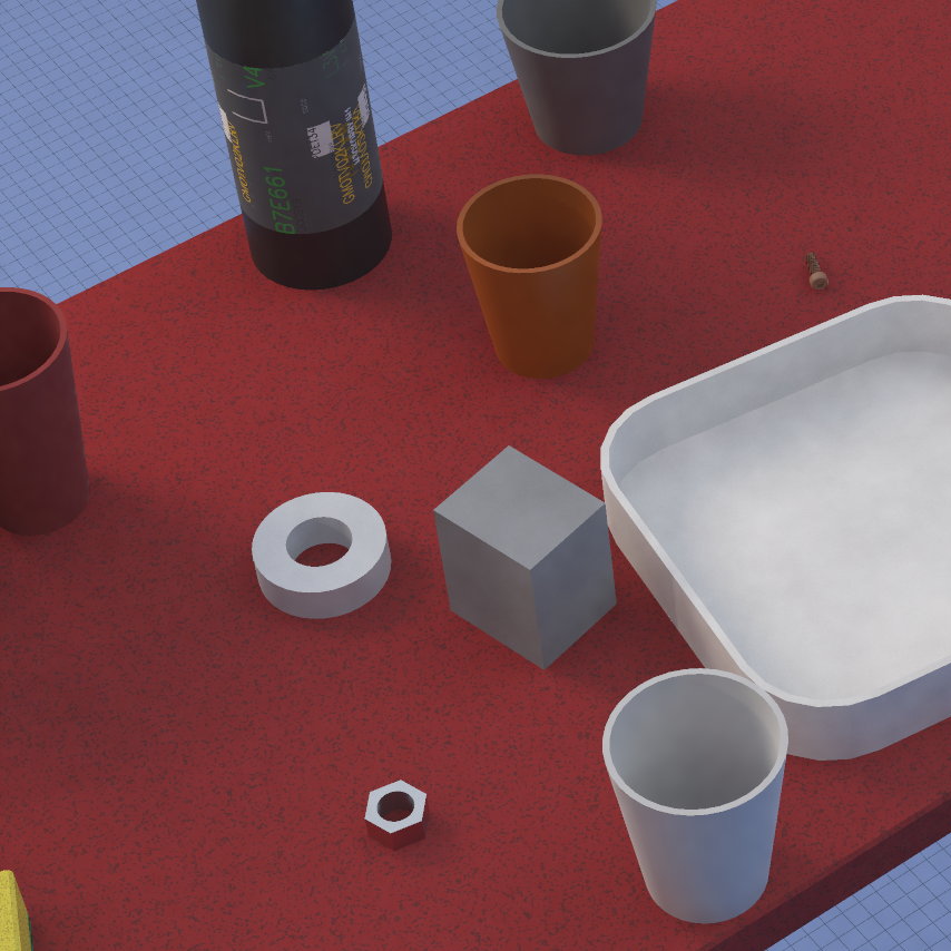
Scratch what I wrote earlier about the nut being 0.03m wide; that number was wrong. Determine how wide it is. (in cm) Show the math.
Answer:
Distance ≈ 139.4 cm
Endpoints: (366, 827), (427, 803)
Span in the image = sqrt((427 - 366)^2 + (827 - 803)^2) = 66 px
Focal length ≈ 3140 px
Real span = distance * span in the image / focal length = 139.4 * 66 / 3140 = 2.9 cm
